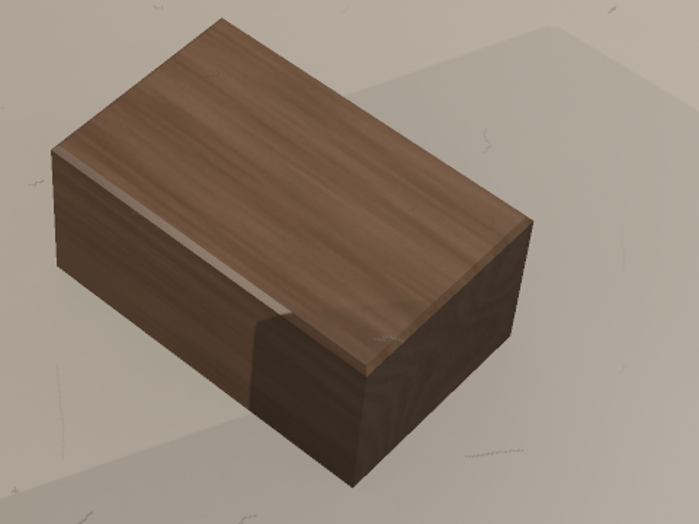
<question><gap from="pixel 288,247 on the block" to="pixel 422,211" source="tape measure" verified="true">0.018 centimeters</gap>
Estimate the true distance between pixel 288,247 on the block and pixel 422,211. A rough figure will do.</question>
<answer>I think there's been a mix-up: it looks like 2 centimeters, not 0.018 centimeters.</answer>
